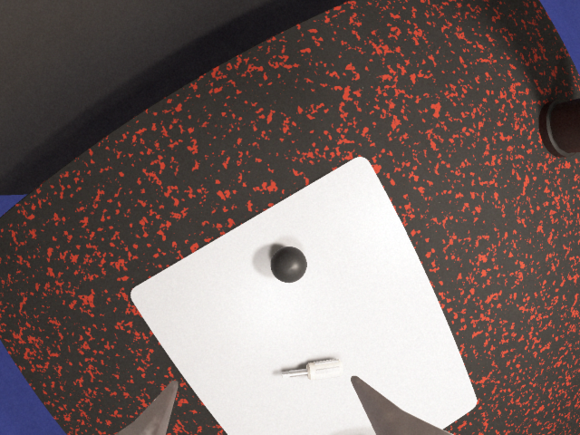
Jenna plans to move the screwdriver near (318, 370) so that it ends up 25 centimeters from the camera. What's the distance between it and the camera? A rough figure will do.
Maybe 44 centimeters.

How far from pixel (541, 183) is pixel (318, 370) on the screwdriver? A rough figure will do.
approx 43 centimeters

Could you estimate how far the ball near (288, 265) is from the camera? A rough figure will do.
Estimated at 41 centimeters.

